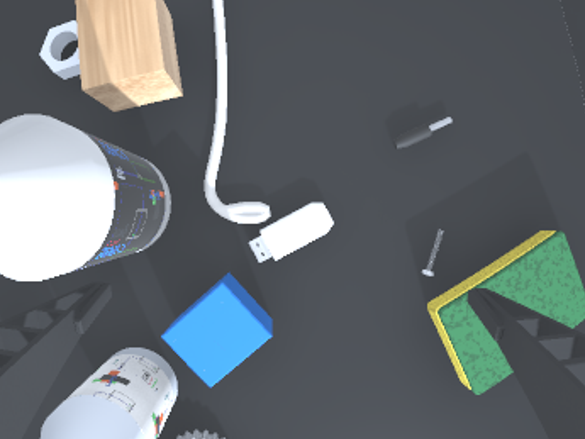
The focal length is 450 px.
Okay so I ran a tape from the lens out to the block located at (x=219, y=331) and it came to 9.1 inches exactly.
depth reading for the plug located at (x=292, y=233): 10.5 inches
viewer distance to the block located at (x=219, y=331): 9.1 inches
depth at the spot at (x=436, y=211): 11 inches
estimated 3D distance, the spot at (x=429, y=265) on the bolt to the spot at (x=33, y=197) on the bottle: 9 inches
